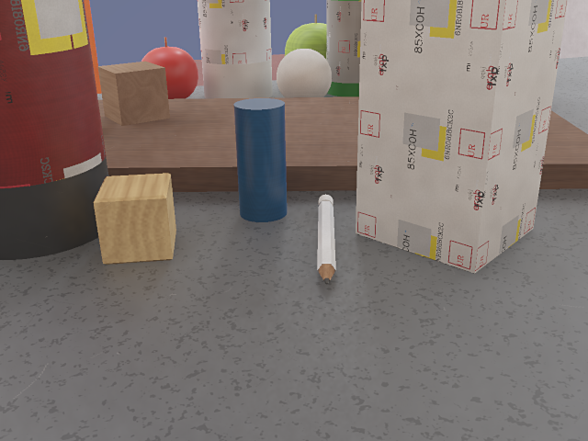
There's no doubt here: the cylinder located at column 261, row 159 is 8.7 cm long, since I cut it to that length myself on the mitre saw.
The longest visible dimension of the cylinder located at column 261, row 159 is 8.7 cm.
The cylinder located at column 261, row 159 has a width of 3.4 cm.
